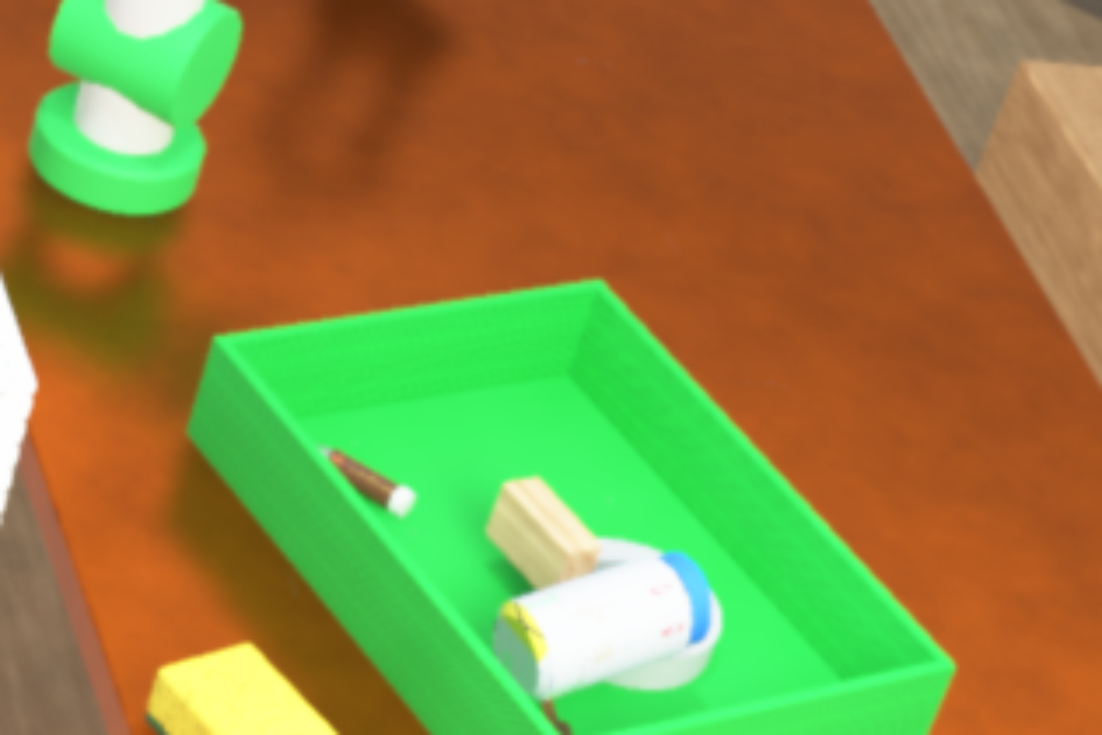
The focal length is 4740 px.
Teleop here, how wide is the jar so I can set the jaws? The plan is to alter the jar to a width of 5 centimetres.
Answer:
6 centimetres.
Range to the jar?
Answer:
281 centimetres.
